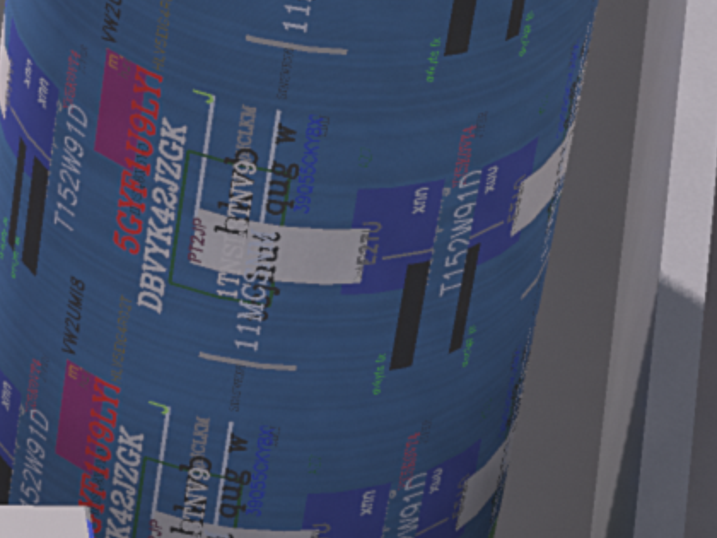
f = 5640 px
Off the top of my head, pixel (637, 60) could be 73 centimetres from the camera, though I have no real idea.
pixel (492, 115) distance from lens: 70.8 centimetres
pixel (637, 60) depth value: 93.5 centimetres
